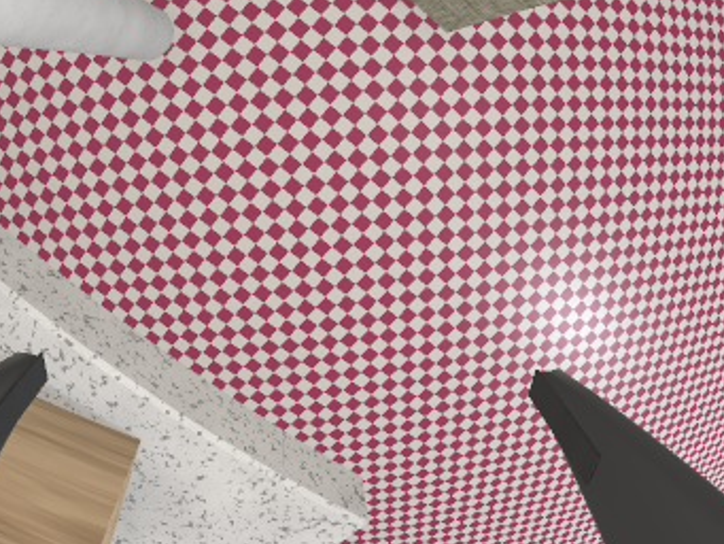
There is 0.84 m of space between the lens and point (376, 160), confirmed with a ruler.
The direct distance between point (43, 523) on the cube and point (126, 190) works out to 0.789 m.
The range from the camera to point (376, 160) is 0.84 m.
